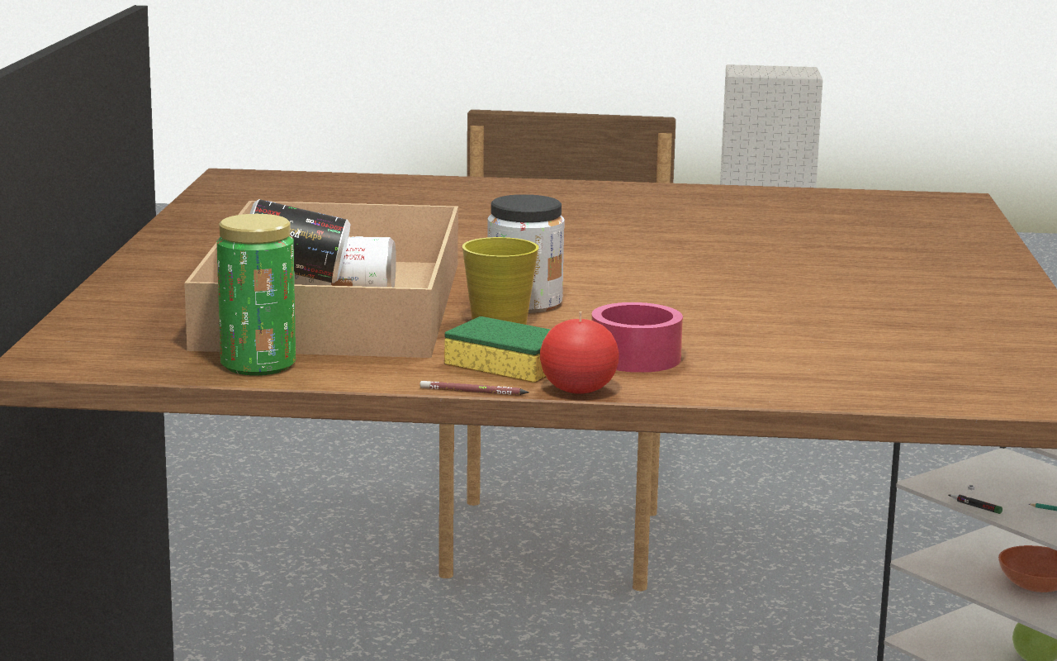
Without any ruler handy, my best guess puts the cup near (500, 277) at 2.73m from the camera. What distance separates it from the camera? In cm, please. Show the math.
Physical span ≈ 7.2 cm
Edges: (466, 276), (532, 282)
Span in pixels = sqrt((532 - 466)^2 + (282 - 276)^2) = 66 px
Focal length ≈ 1910 px
Distance = focal length * physical span / span in pixels = 1910 * 7.2 / 66 = 208.4 cm
